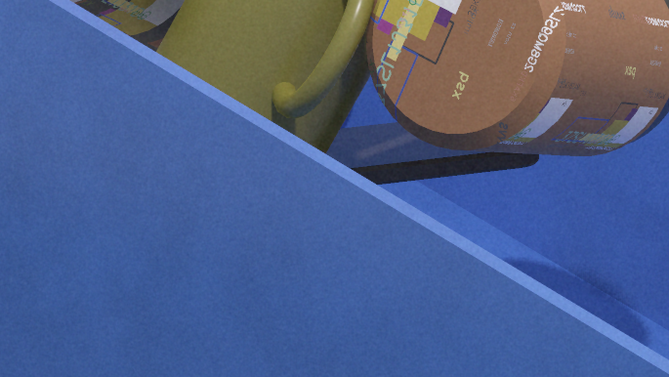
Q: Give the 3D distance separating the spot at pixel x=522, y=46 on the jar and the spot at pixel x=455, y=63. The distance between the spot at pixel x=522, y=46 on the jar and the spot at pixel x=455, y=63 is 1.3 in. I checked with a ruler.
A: 1.3 in
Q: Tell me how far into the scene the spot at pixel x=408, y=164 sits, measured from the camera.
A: 48.3 in
